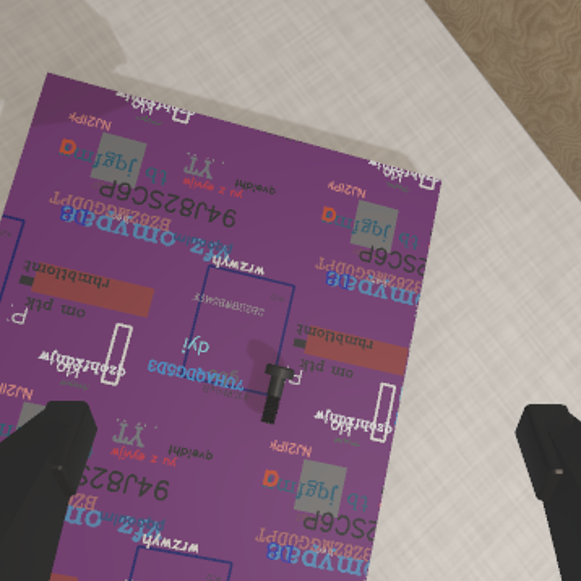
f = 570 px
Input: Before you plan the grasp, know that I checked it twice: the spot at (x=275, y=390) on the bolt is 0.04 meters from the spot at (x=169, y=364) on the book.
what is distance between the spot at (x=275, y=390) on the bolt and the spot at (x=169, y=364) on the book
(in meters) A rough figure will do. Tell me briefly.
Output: Straight line: 0.04 meters.
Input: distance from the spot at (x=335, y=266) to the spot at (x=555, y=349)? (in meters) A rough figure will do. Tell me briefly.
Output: I get 0.11 meters.
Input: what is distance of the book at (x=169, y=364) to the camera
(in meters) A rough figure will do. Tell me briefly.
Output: It's 0.21 meters away.
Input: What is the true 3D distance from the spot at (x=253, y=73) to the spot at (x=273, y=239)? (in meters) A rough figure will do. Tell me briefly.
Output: I get 0.08 meters.
